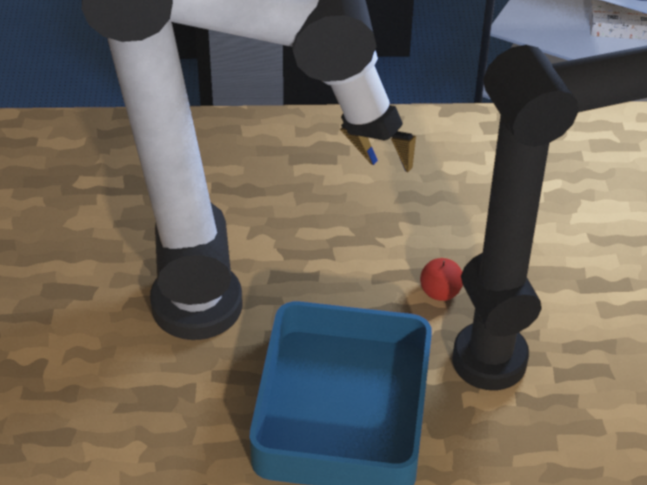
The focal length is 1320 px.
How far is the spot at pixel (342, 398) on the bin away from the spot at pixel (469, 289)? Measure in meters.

0.24

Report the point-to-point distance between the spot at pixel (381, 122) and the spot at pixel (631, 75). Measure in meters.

0.34

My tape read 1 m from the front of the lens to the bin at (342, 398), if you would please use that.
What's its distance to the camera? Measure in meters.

1

